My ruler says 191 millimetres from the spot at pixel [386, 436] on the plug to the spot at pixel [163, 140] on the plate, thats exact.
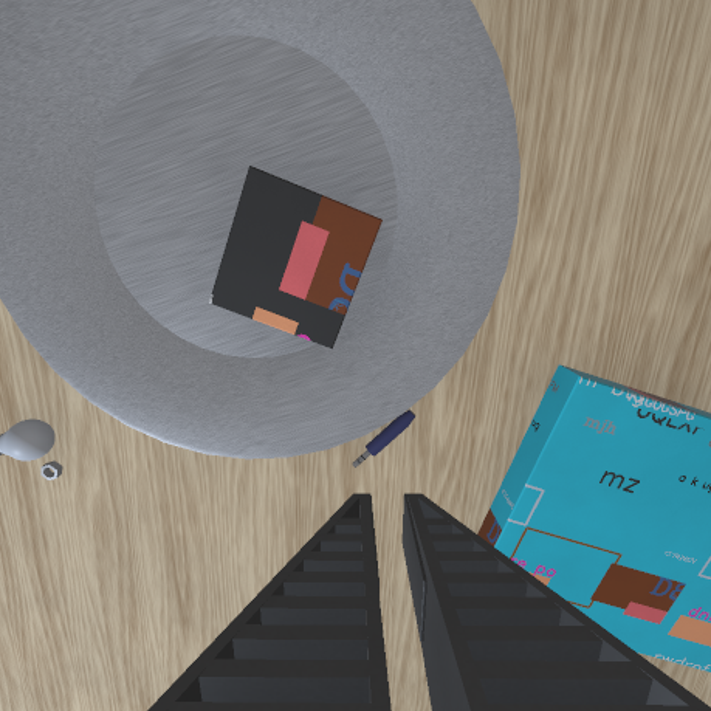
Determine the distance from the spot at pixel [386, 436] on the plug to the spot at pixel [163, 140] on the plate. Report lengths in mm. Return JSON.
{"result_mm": 191}
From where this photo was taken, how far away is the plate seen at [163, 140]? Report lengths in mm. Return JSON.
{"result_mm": 194}
